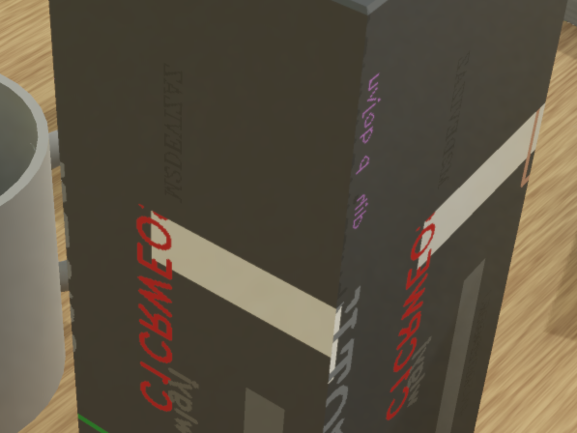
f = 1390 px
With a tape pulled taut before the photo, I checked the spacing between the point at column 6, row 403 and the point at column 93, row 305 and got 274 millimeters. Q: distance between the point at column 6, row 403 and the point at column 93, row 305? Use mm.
274

